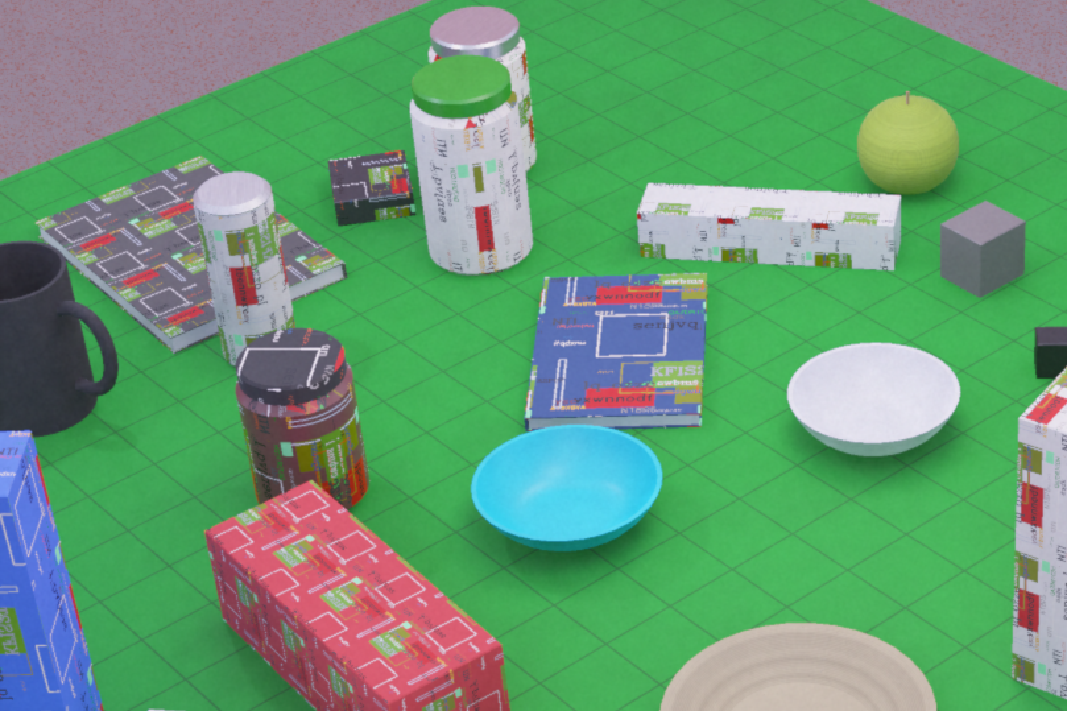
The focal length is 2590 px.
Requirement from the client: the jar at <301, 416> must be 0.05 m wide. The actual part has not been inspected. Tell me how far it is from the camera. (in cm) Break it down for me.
Actual span ≈ 7.3 cm
Endpoints: (243, 431), (358, 412)
Apparent span = √((358 − 243)² + (431 − 412)²) = 117 px
Distance = focal length × actual span / apparent span = 2590 × 7.3 / 117 = 161.6 cm
